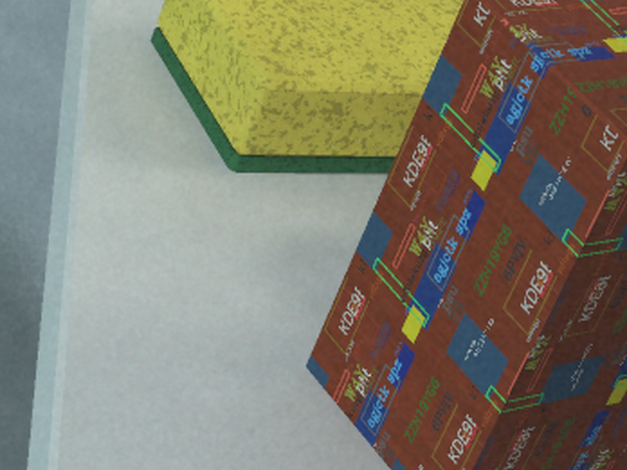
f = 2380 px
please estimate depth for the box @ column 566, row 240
56.6 centimetres

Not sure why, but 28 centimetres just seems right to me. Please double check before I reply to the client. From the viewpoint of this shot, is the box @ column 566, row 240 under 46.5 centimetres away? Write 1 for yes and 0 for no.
0

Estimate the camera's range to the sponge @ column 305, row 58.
71.5 centimetres

